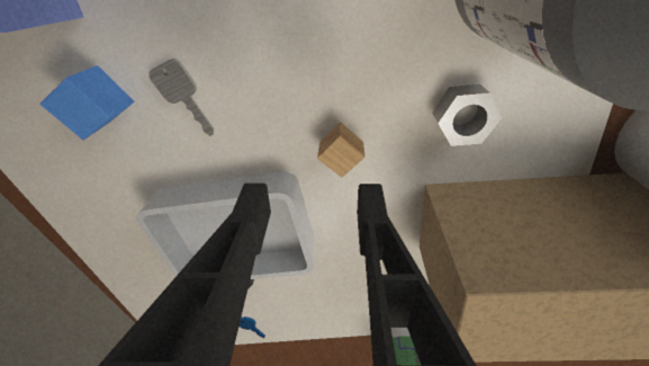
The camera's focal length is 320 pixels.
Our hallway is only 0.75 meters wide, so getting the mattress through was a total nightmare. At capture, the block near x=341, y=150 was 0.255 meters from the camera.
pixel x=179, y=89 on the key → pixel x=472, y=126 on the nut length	0.241 meters
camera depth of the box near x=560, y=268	0.207 meters
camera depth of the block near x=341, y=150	0.255 meters
